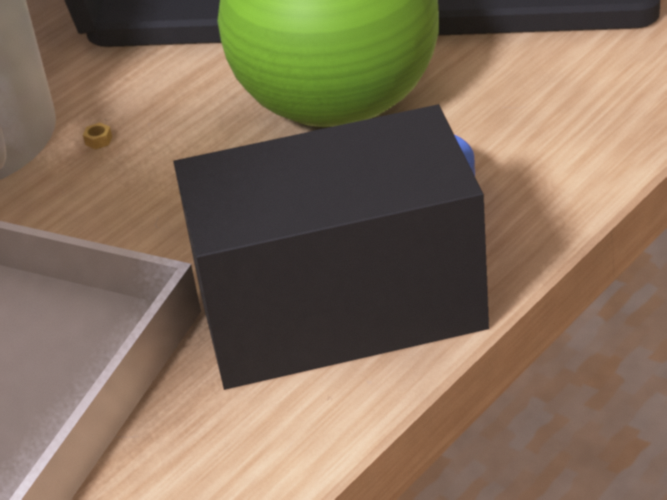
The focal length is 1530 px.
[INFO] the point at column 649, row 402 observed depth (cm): 157.4
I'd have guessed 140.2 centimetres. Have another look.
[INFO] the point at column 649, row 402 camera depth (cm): 157.4
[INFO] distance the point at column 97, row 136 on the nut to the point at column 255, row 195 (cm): 14.1
